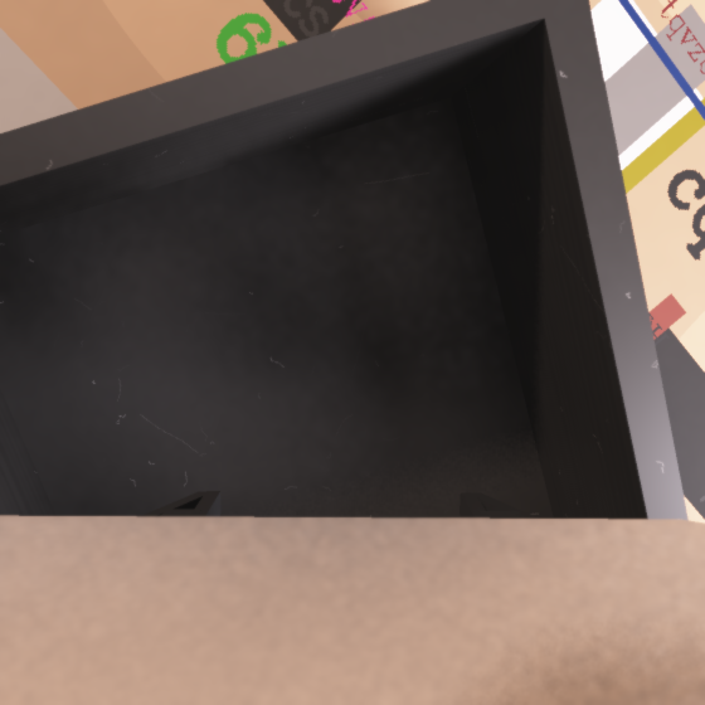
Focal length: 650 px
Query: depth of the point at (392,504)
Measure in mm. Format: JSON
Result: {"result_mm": 165}
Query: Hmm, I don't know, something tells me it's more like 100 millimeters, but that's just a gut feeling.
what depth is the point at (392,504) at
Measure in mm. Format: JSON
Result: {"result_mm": 165}
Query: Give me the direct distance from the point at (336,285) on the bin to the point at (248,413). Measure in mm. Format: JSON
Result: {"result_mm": 38}
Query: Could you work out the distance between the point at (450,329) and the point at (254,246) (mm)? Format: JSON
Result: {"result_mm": 50}
